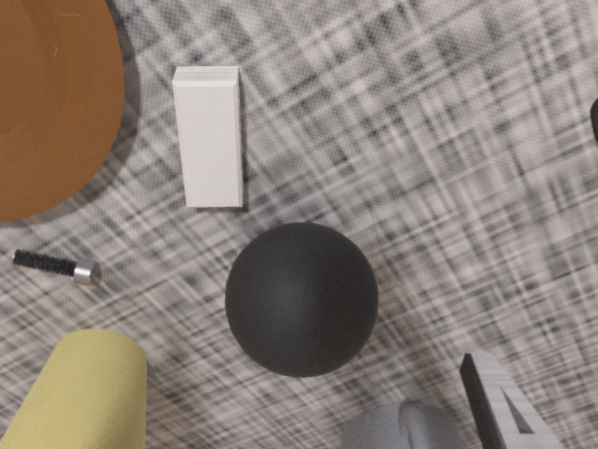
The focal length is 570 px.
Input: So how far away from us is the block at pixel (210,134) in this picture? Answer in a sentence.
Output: Measured from the camera, the block at pixel (210,134) is 21.6 centimetres away.
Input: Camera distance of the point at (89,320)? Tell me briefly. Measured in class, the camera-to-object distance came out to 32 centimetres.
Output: The scene depth at the point at (89,320) is 32 centimetres.
